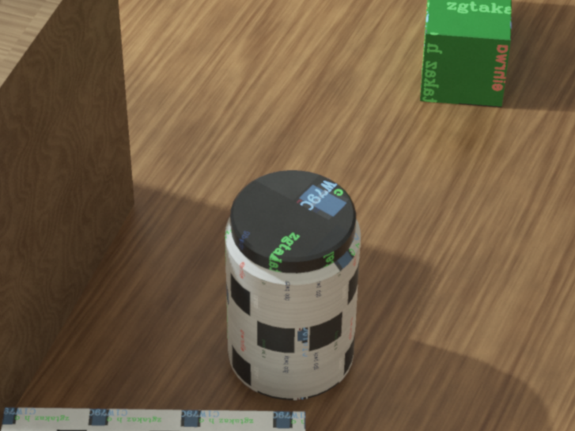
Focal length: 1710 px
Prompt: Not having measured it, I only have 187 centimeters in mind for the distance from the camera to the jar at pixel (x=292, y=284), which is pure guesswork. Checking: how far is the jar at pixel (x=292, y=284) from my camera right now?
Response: It's 108 centimeters away.

